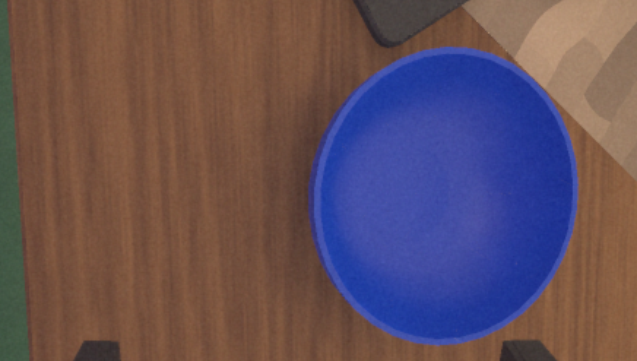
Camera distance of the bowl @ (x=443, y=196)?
34.4 centimeters

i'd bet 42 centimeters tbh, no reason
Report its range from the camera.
34.4 centimeters

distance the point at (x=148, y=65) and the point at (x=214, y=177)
6.3 centimeters

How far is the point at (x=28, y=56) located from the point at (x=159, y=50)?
6 centimeters

